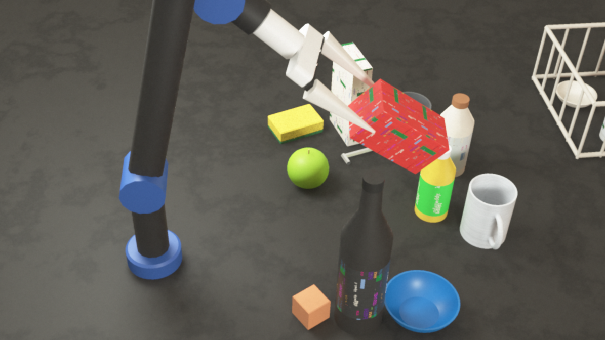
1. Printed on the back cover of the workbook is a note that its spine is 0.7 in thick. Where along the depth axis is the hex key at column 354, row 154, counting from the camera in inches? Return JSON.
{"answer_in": 63}
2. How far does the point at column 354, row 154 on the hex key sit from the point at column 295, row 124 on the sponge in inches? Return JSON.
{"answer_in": 5}
